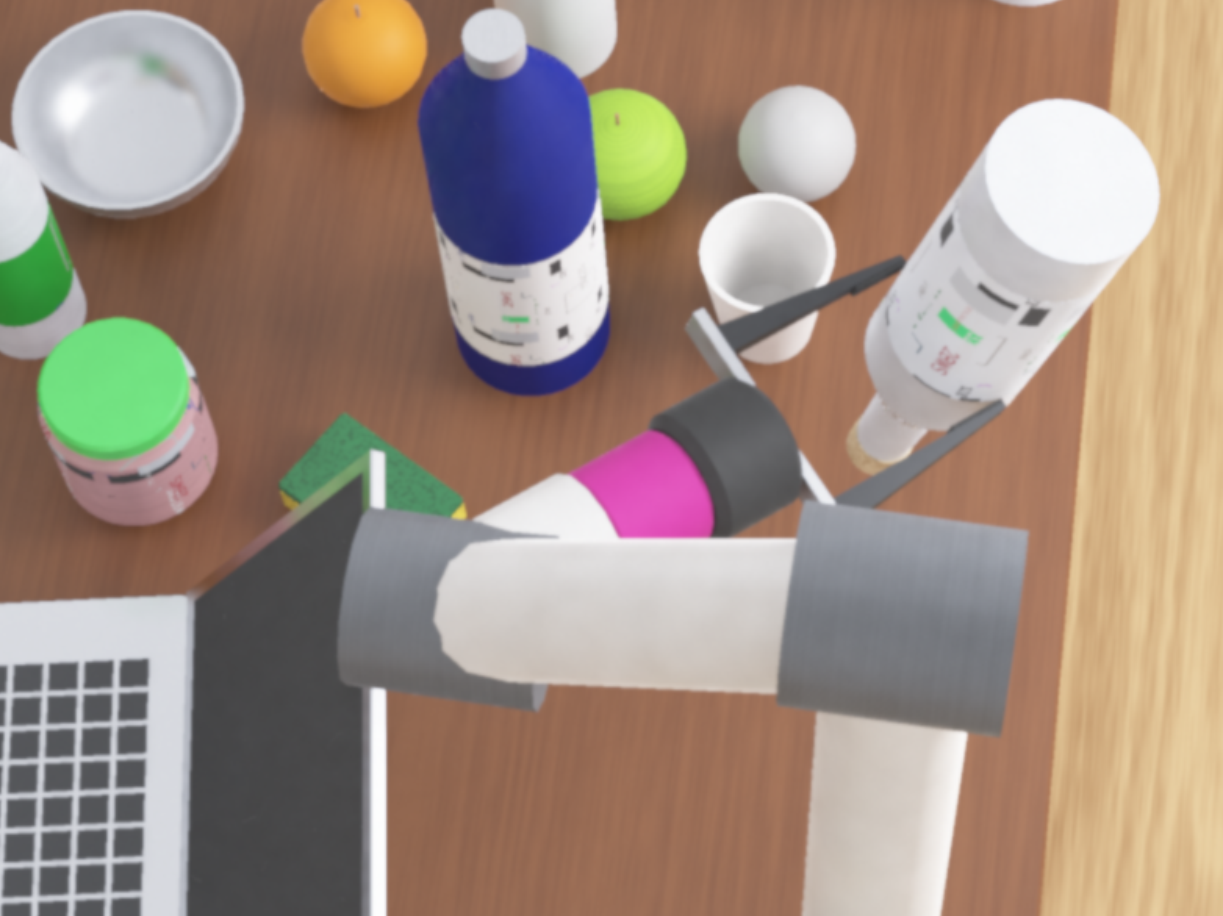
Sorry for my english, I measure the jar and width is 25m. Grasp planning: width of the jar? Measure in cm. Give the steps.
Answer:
25m can't be right, so I'll go by the picture.
Distance ≈ 179.7 cm
Edges: (50, 448), (201, 395)
Size in the image = √((201 − 50)² + (448 − 395)²) = 160 px
Focal length ≈ 3360 px
True size = distance × size in the image ÷ focal length = 179.7 × 160 ÷ 3360 = 8.6 cm
